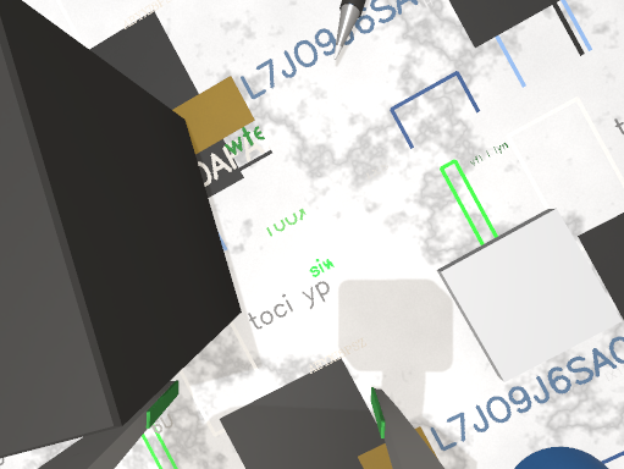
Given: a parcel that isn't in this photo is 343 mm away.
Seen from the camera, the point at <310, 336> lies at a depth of 136 mm.
